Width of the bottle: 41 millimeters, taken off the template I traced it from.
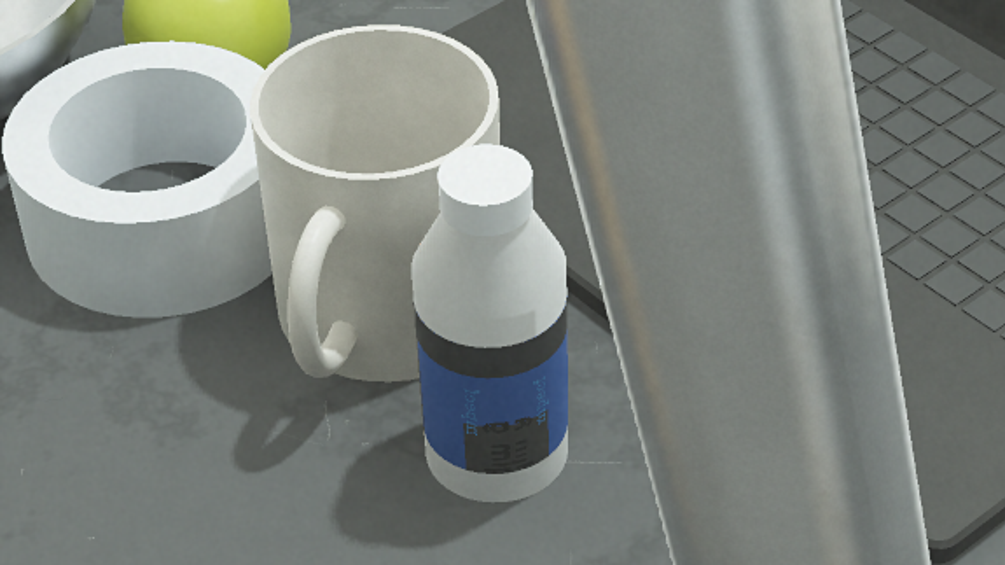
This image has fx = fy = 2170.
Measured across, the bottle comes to 41 millimeters.
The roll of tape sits 722 millimeters from the camera.
